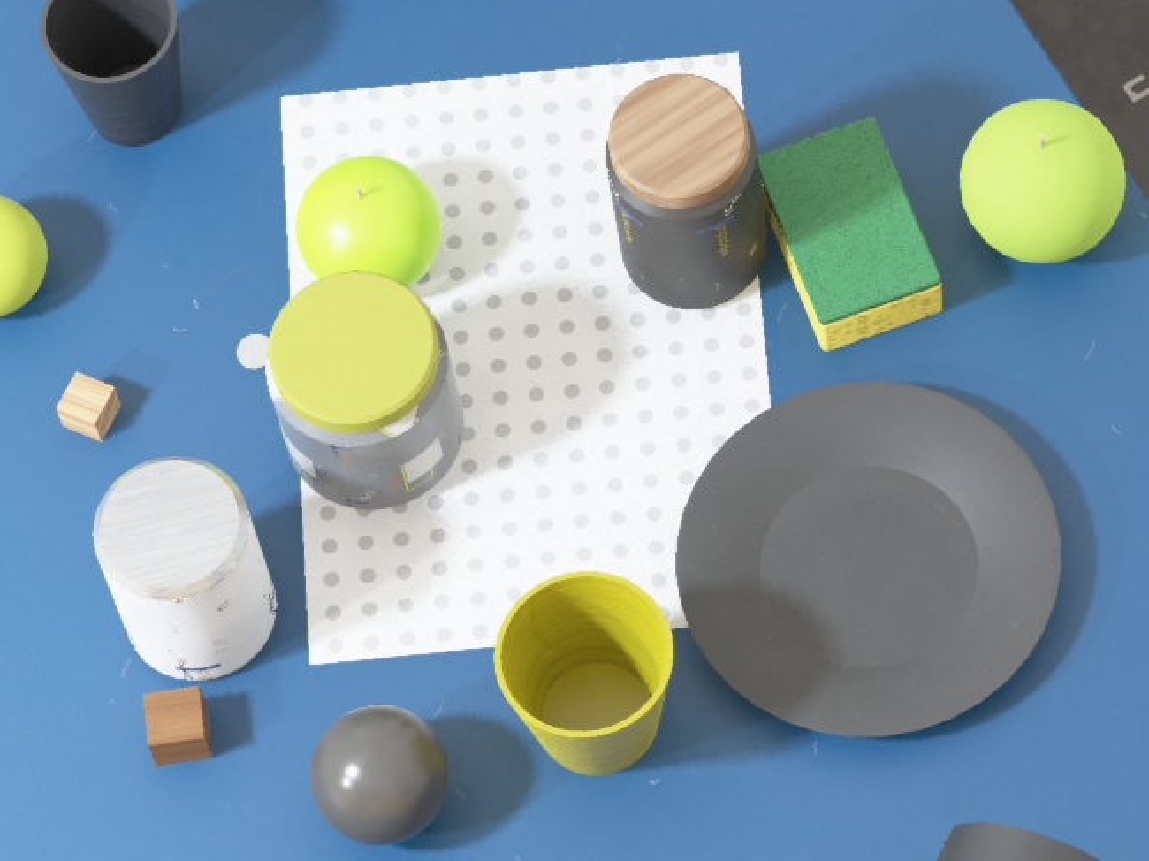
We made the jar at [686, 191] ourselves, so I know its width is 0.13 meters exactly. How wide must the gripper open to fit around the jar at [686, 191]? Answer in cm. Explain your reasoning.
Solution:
Real span = 13.0 cm (from the question)
So the width is 13.0 cm.
